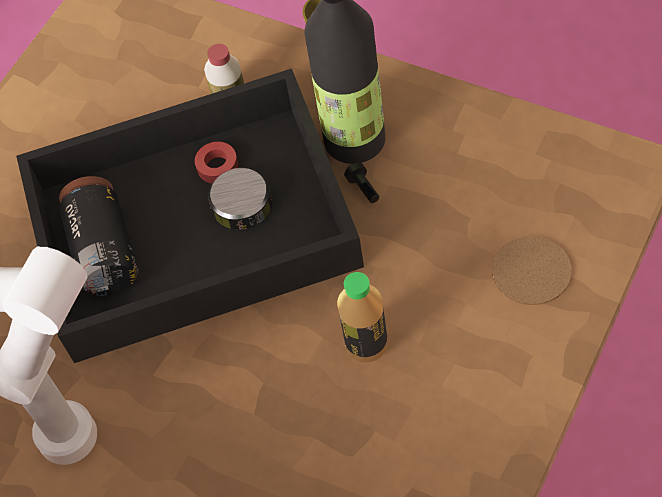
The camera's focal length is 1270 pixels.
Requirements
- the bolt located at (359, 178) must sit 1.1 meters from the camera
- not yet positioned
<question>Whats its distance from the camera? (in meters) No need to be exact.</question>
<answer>1.7 meters.</answer>
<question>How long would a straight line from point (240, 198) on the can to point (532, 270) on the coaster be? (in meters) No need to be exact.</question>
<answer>0.4 meters.</answer>
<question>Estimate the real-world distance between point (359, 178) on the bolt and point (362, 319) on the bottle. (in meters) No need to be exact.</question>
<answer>0.3 meters.</answer>
